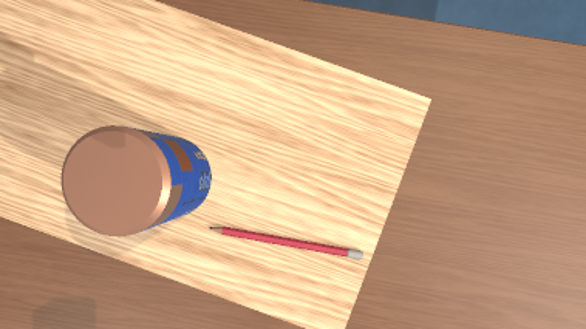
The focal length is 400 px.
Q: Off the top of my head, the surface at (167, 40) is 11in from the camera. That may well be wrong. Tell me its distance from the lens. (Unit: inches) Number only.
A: 15
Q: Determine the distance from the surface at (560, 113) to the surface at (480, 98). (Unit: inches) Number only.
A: 3
